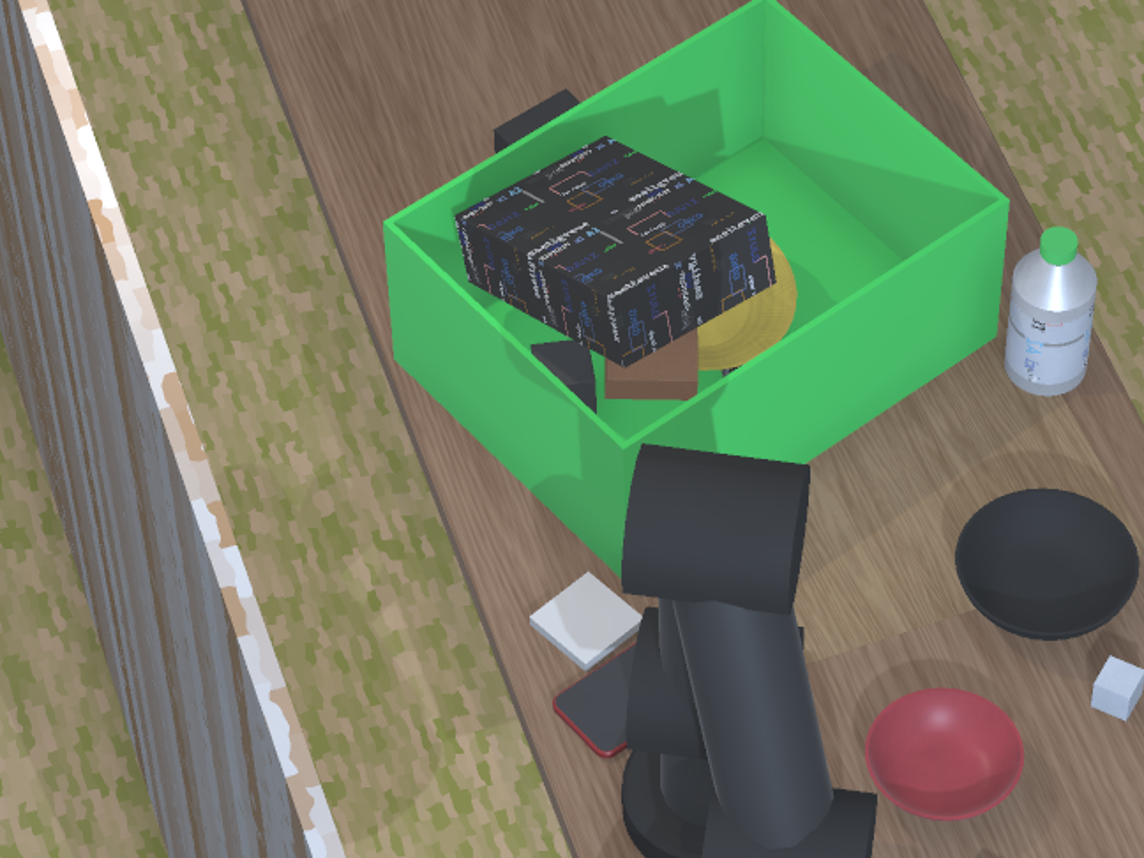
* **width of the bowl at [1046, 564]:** 14 centimetres
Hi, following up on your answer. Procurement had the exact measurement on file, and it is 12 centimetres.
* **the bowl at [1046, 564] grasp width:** 12 centimetres
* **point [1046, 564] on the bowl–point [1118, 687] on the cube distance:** 12 centimetres
